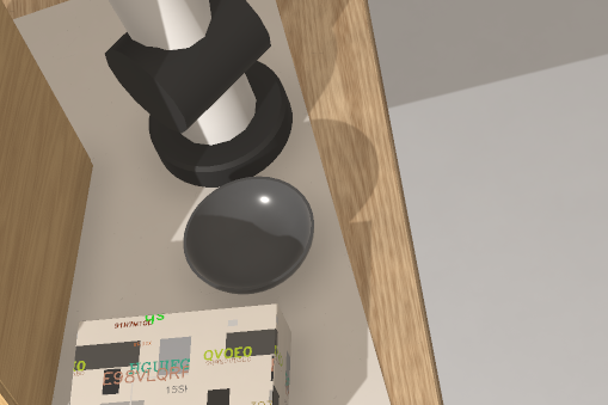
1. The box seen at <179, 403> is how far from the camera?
About 6.2 feet.
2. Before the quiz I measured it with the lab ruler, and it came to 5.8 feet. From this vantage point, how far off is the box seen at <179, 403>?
5.8 feet.
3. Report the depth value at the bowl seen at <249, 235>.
About 6.2 feet.
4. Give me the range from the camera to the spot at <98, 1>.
About 6.9 feet.
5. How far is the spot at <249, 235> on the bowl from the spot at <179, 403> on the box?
About 0.7 feet.
